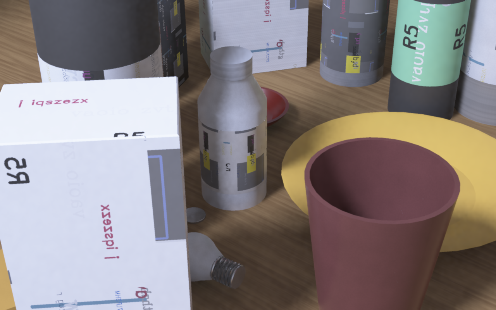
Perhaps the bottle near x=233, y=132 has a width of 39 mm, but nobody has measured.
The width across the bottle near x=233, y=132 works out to 50 mm.
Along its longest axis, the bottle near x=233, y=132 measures 124 mm.
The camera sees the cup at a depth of 409 mm.
